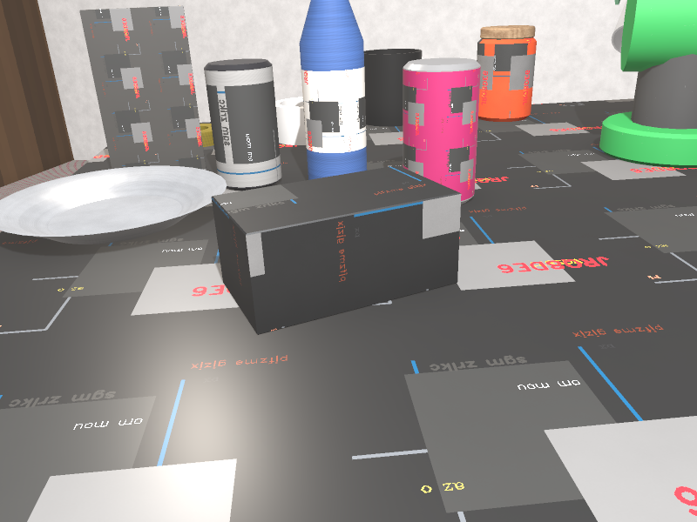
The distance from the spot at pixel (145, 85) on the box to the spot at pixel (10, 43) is 3.81 m.
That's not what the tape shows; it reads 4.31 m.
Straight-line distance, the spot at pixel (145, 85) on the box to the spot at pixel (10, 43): 4.31 m.
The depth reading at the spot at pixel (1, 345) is 0.39 m.
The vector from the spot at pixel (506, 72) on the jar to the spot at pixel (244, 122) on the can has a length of 0.49 m.
